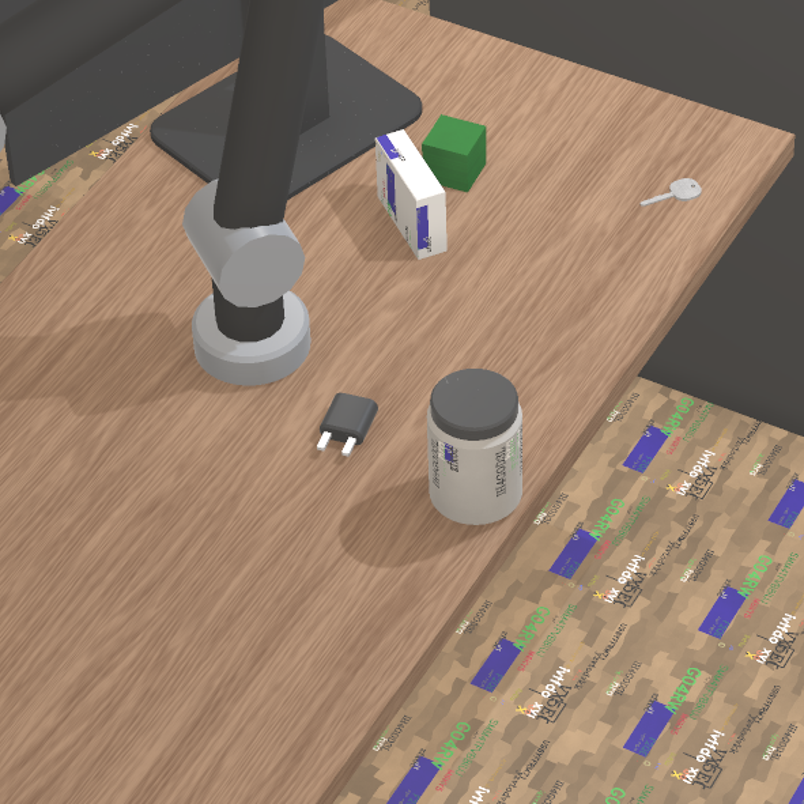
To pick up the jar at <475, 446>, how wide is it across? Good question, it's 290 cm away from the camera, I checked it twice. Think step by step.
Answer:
Depth = 290.0 cm (given)
Opposite edges: (427, 446), (521, 446)
Size in pixels = 521 − 427 = 94 px
Focal length ≈ 3050 px
Real size = depth × size in pixels ÷ focal length = 290.0 × 94 ÷ 3050 = 8.9 cm
